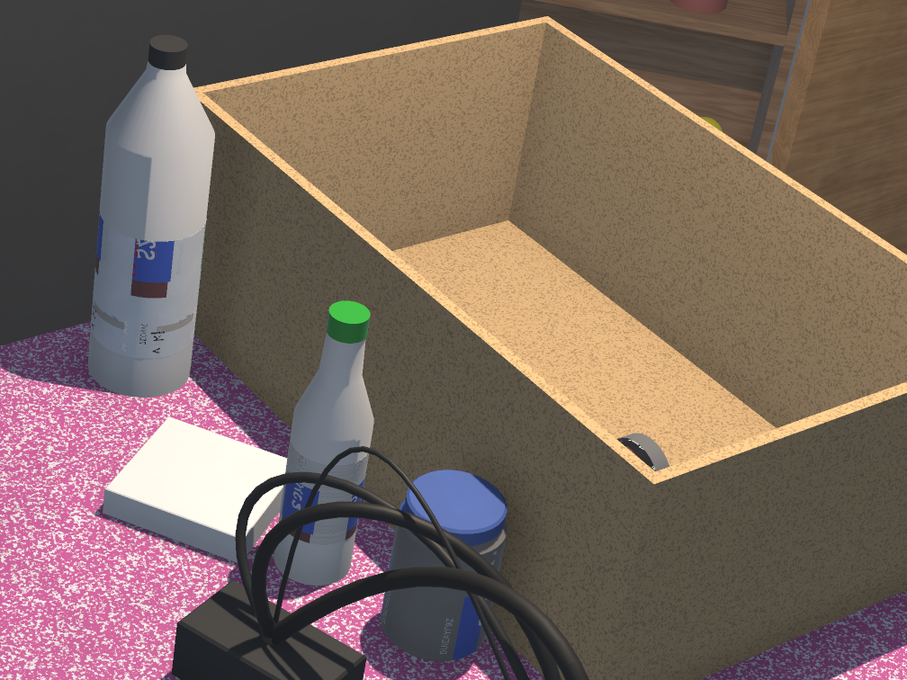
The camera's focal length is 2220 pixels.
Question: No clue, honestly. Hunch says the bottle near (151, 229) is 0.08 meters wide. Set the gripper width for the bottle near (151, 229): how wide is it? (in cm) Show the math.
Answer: Depth ≈ 179.9 cm
Edge pixels: (99, 212), (205, 220)
Size in the image = √((205 - 99)² + (220 - 212)²) = 106 px
Actual size = depth × size in the image / focal length = 179.9 × 106 / 2220 = 8.6 cm
